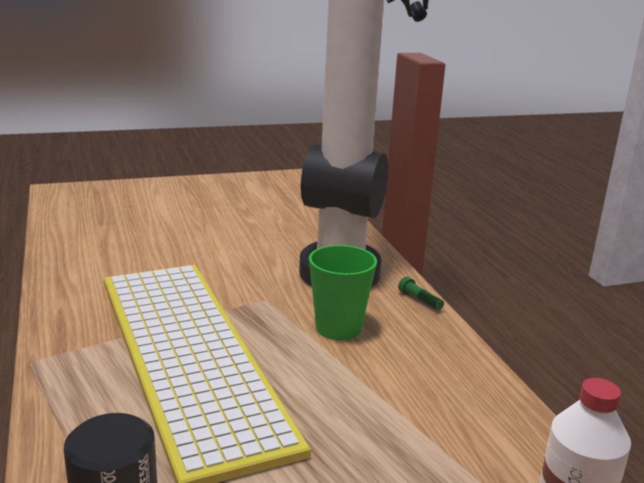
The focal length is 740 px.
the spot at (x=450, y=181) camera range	4325 millimeters
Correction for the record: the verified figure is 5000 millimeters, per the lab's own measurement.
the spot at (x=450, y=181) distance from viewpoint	5000 millimeters
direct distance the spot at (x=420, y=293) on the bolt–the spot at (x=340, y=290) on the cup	200 millimeters
